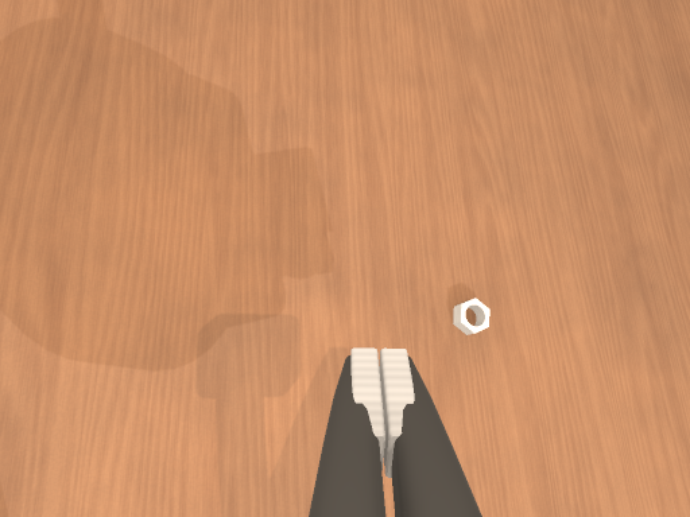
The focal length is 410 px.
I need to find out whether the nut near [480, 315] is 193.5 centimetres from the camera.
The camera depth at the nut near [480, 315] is 17.4 centimetres.
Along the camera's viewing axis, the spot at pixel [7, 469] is 12.7 centimetres out.
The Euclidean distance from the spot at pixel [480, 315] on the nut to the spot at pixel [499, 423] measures 4.3 centimetres.
